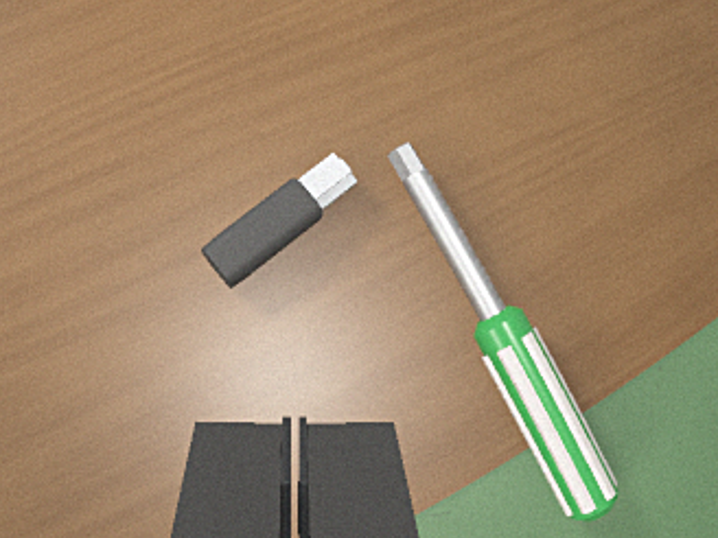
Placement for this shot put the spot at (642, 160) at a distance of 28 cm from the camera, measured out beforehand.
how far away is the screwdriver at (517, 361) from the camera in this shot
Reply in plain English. 23.5 cm.
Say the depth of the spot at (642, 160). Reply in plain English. The camera is 28 cm from the spot at (642, 160).
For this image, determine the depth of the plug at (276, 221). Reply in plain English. 23.4 cm.
